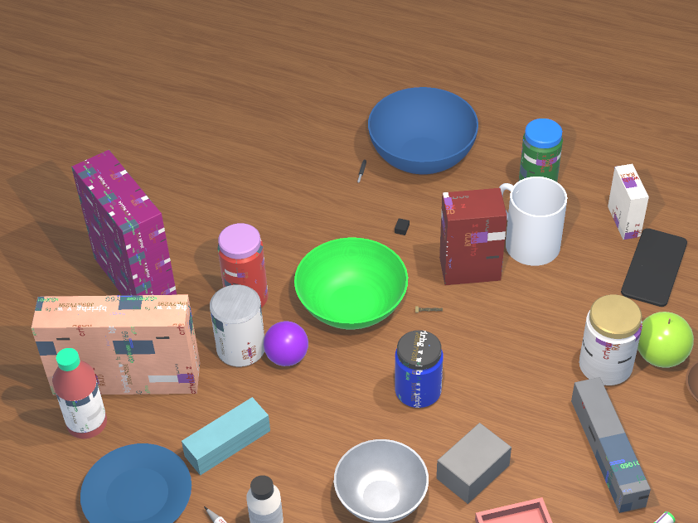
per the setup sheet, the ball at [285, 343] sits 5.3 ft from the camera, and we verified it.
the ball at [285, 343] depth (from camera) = 5.3 ft
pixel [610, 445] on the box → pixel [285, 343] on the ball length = 1.3 ft
